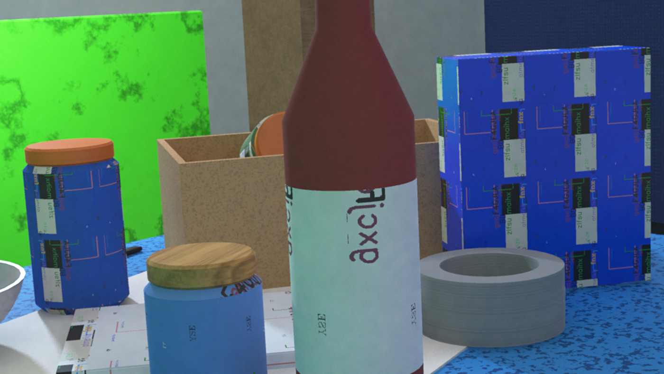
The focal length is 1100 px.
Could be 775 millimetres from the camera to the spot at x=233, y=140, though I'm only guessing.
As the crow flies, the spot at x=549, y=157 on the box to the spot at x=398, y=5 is 4524 millimetres.
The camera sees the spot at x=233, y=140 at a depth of 1163 millimetres.
